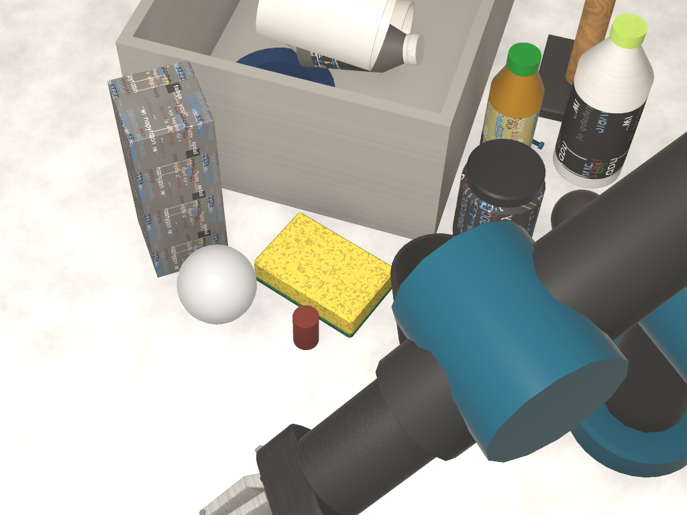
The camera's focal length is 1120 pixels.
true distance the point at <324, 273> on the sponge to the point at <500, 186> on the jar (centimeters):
17.5
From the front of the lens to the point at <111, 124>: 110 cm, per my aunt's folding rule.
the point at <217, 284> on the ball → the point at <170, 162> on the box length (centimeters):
11
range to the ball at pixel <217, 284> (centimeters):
92.2
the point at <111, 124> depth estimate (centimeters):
110
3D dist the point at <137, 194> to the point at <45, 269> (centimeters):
13.8
